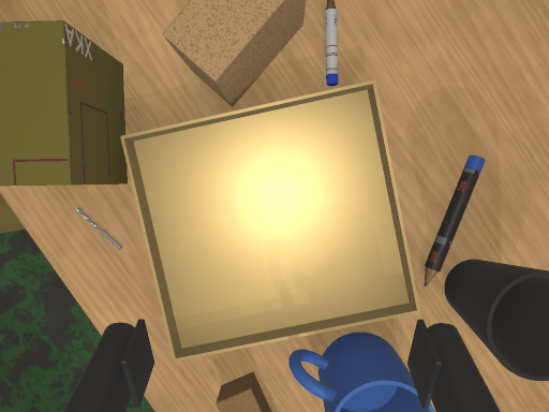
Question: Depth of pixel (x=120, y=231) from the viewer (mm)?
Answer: 358

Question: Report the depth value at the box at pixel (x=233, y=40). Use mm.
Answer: 255

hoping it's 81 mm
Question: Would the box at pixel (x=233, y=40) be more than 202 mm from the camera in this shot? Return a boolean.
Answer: True

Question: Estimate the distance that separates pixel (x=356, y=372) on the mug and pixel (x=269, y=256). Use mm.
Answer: 121

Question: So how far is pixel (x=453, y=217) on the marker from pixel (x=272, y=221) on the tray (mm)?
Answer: 159

